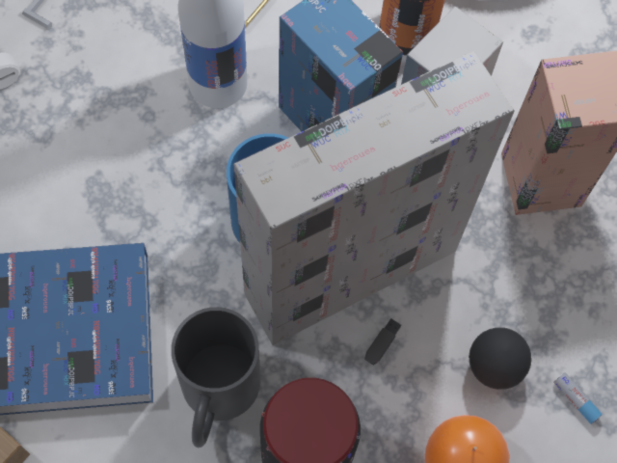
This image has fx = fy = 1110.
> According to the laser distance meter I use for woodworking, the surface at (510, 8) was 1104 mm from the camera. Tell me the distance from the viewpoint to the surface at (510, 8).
1104 mm
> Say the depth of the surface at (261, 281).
855 mm
